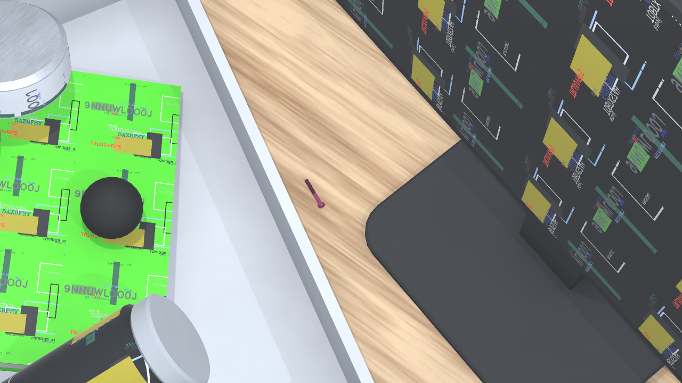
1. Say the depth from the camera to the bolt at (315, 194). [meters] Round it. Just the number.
1.05
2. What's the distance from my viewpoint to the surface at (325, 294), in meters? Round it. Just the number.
0.9
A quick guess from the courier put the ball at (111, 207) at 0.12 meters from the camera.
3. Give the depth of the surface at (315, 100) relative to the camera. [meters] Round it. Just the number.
1.07
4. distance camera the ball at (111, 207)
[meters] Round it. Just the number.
0.95
